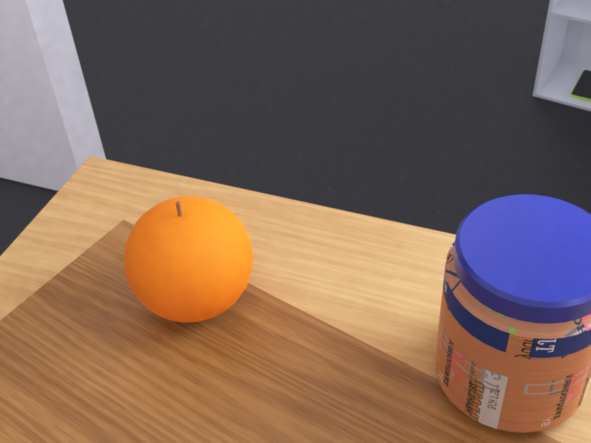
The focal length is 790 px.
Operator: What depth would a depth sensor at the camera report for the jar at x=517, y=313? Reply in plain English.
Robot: 367 millimetres or so.
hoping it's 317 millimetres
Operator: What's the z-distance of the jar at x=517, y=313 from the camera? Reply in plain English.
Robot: 367 millimetres from the camera.
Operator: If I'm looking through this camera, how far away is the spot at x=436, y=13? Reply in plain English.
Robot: Maybe 2559 millimetres.
